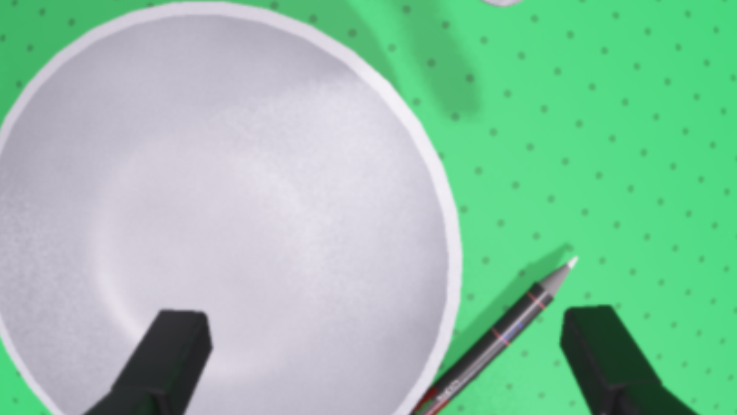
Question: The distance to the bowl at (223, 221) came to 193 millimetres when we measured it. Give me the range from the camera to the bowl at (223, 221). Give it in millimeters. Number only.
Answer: 193

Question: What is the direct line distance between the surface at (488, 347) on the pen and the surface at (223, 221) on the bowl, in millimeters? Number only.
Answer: 100

